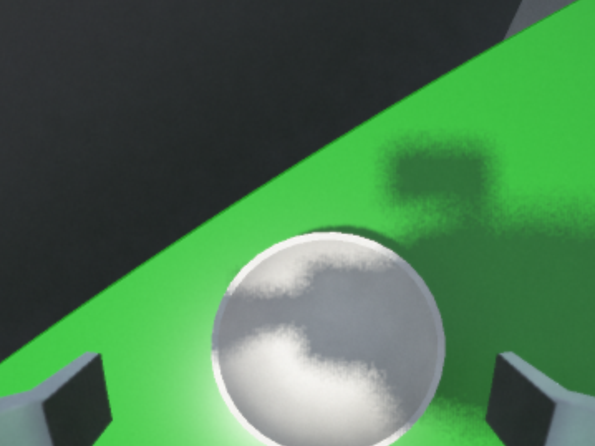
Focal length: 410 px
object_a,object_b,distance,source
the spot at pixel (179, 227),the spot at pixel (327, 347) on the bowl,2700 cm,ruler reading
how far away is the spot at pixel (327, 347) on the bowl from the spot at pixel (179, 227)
2700 cm can't be right. It looks like about 71 cm.
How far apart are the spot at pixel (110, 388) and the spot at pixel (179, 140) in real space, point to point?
About 43 cm
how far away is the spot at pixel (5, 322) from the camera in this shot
About 72 cm
